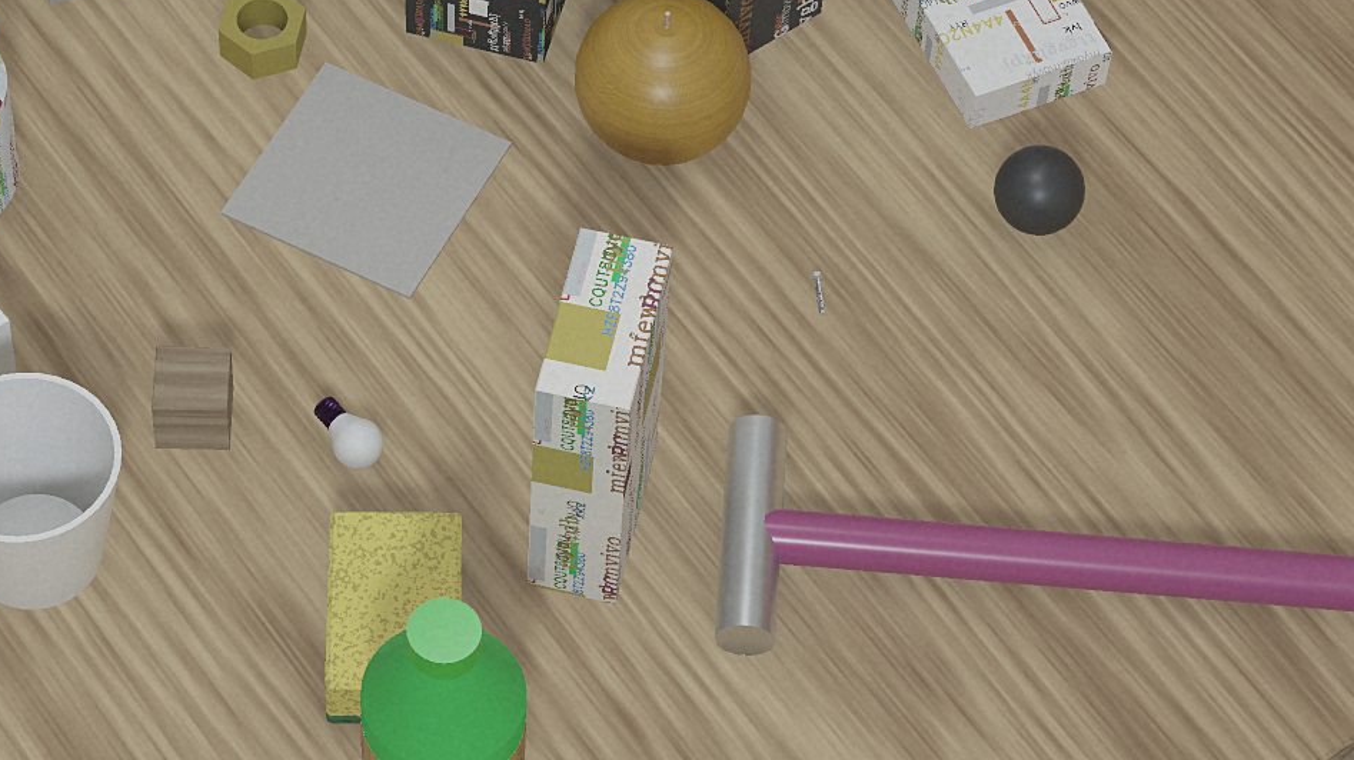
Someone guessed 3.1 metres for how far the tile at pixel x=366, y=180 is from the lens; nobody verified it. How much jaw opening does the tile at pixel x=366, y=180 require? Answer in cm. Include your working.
Depth ≈ 202.7 cm
Opposite edges: (273, 137), (461, 221)
Size in pixels = √((461 - 273)² + (221 - 137)²) = 206 px
Focal length ≈ 4240 px
Real size = depth × size in pixels / focal length = 202.7 × 206 / 4240 = 9.8 cm
